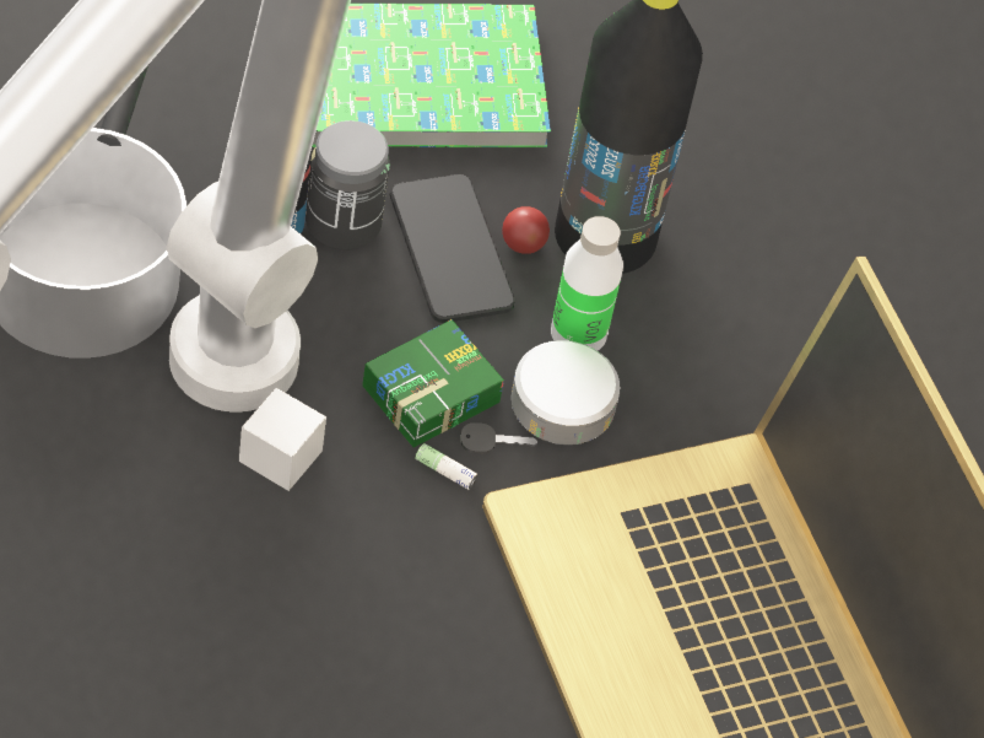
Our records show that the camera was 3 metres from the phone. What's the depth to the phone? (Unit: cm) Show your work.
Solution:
Distance = 300.0 cm (from the question)
So the depth is 300.0 cm.
